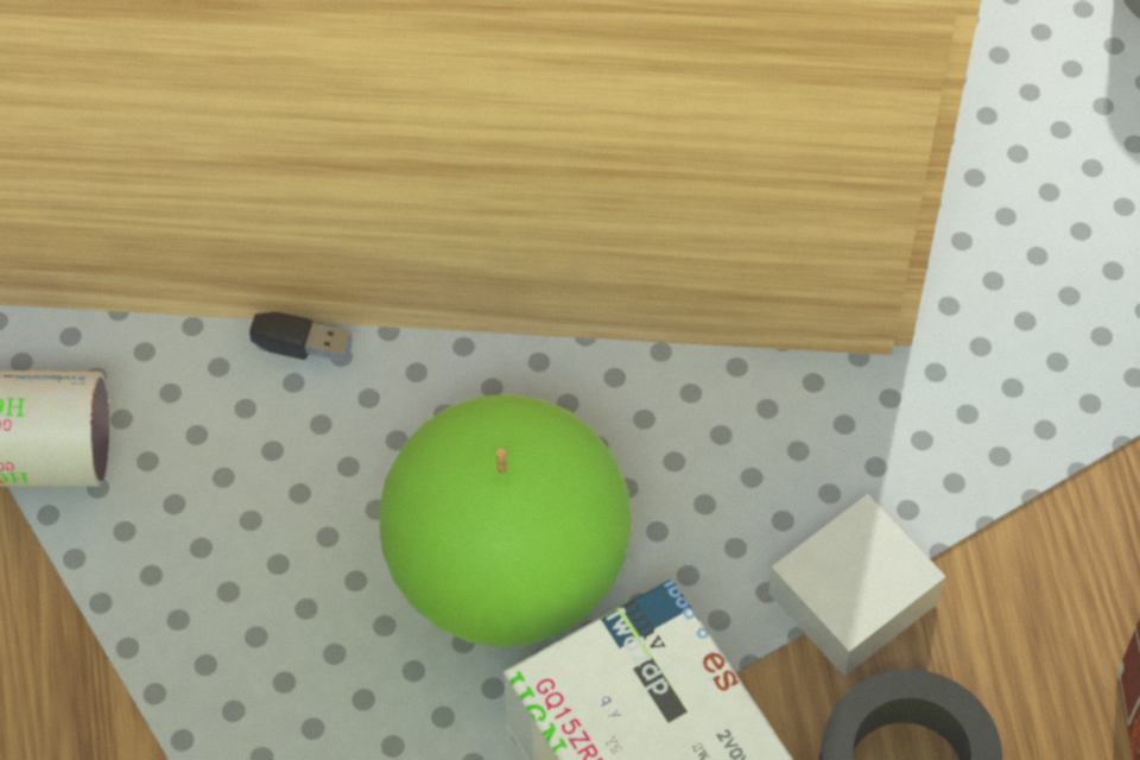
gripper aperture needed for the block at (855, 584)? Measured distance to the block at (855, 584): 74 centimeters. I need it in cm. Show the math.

Distance from the camera = 74.0 cm (as stated)
Edges: (800, 627), (911, 540)
Size in pixels = √((911 - 800)² + (627 - 540)²) = 141 px
Focal length ≈ 2990 px
True size = distance from the camera × size in pixels / focal length = 74.0 × 141 / 2990 = 3.5 cm
